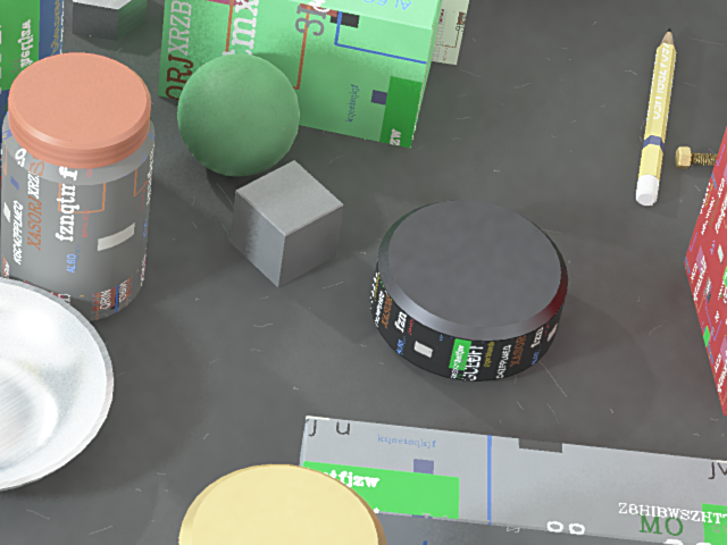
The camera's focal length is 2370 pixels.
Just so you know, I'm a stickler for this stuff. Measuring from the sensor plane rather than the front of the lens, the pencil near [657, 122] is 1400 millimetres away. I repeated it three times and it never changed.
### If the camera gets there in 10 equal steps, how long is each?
140 millimetres

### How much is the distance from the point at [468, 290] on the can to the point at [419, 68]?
152 millimetres

